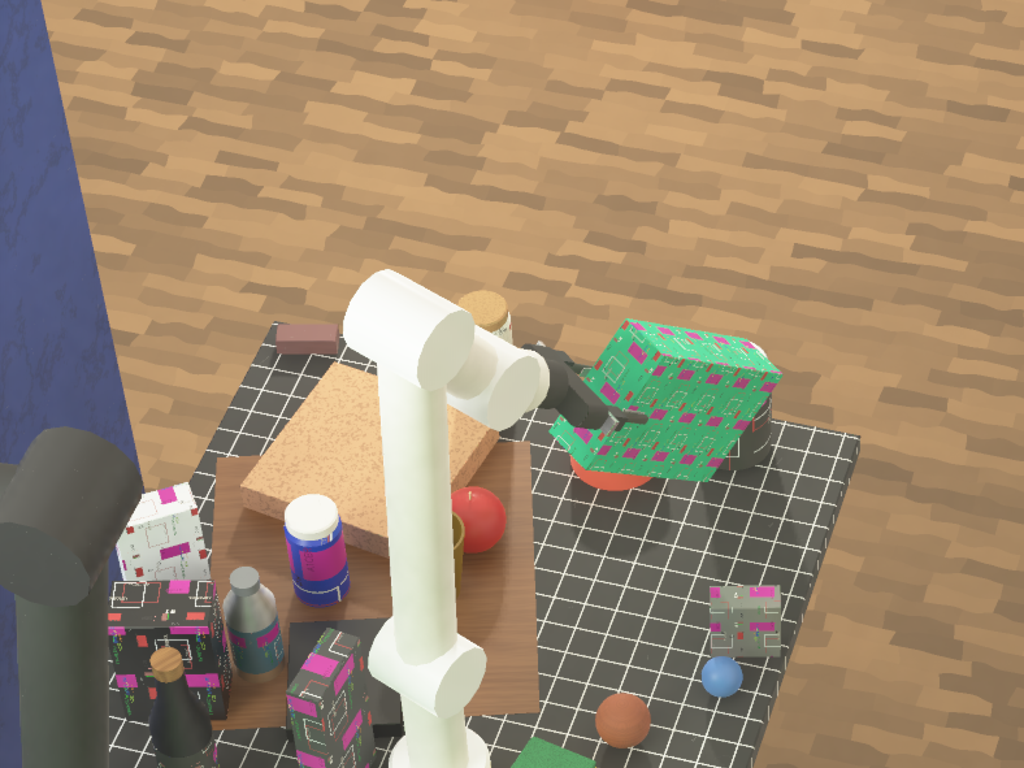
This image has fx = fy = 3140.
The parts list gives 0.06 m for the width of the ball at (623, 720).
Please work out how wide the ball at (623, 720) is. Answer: 0.06 m
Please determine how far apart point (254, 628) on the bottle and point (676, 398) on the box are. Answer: ~0.54 m
